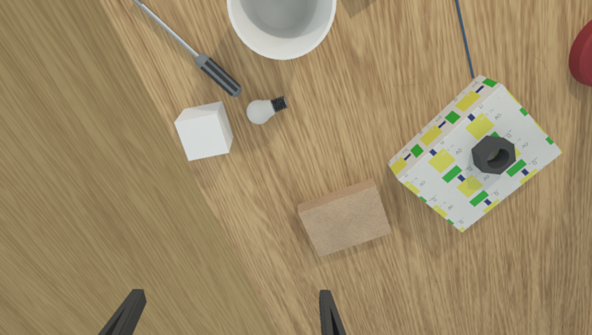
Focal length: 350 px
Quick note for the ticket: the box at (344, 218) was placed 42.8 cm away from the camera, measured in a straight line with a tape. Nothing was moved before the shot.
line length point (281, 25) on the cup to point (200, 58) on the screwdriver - 8.4 cm
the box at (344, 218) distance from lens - 42.8 cm
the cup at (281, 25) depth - 34.1 cm
